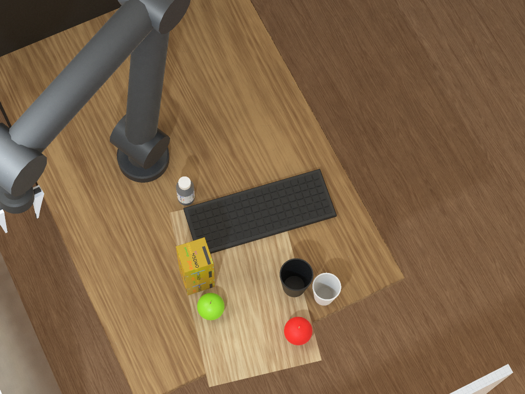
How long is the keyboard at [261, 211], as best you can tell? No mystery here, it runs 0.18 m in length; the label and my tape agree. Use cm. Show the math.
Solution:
Actual size = 18.0 cm (given)
There's nothing to calculate: the length is 18.0 cm.
